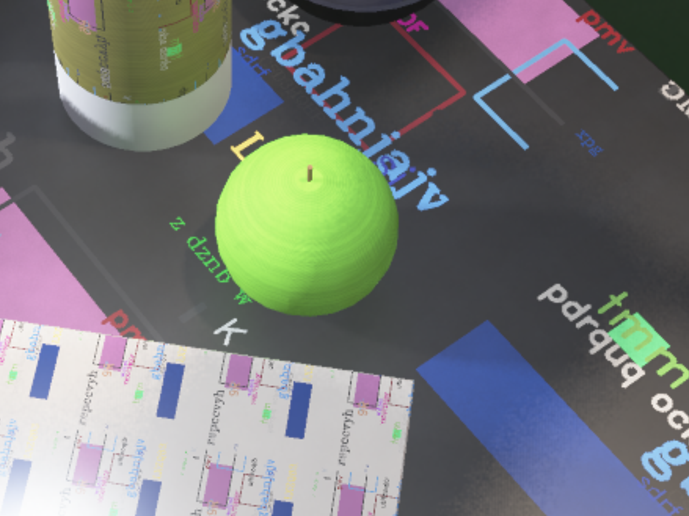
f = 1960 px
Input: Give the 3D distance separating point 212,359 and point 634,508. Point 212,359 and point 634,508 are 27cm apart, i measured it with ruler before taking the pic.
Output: 27cm
